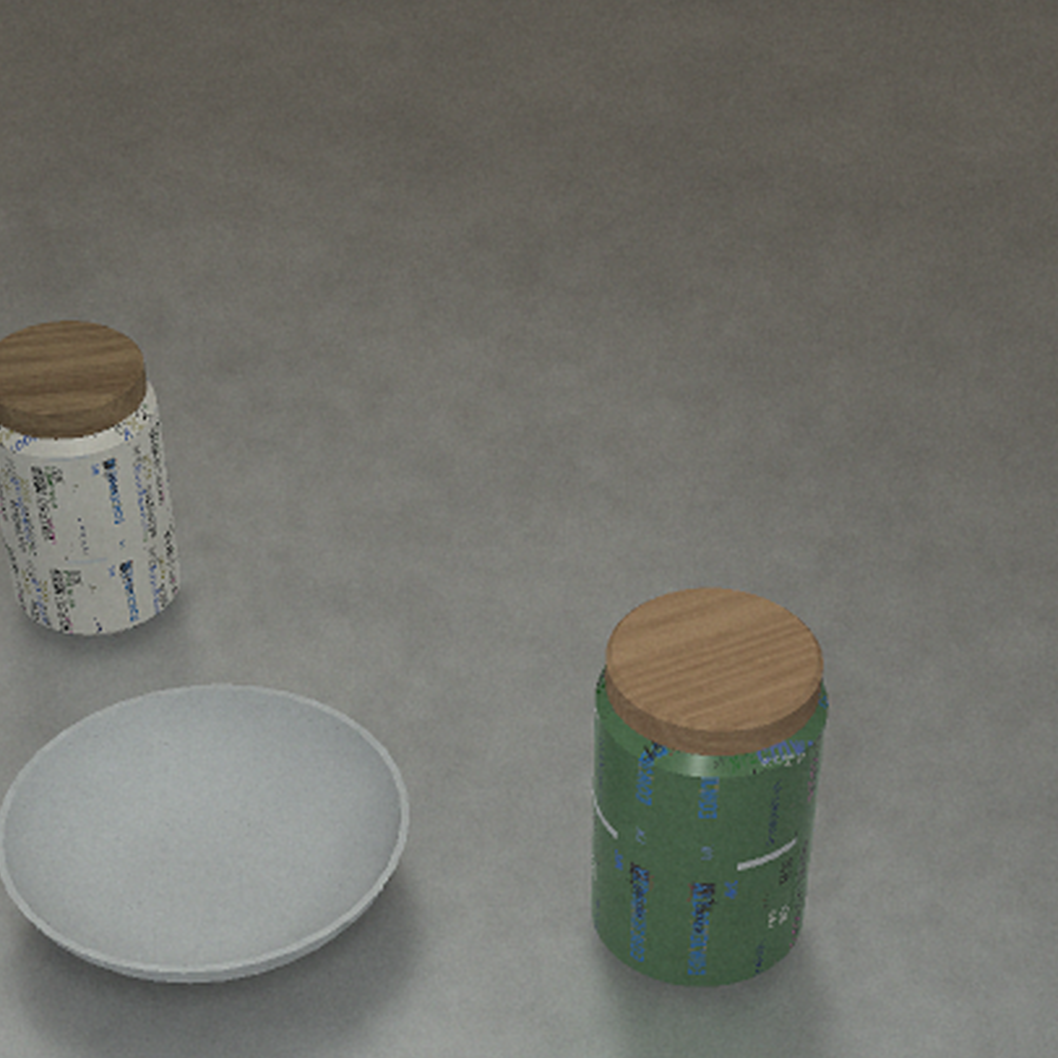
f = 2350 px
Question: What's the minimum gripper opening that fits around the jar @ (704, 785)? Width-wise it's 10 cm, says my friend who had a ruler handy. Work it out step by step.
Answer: Physical span ~ 10.0 cm (from the question)
No estimate is needed, so the answer is 10.0 cm.
